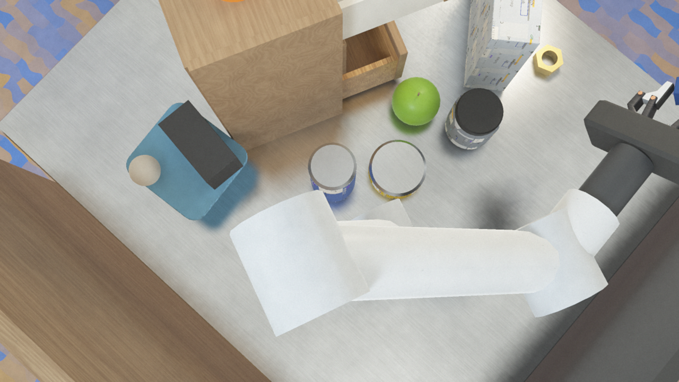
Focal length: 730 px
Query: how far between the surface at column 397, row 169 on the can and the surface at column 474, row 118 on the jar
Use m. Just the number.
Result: 0.135
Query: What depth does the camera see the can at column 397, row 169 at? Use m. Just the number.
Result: 1.075
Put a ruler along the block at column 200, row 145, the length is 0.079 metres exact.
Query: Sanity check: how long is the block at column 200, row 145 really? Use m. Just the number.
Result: 0.079
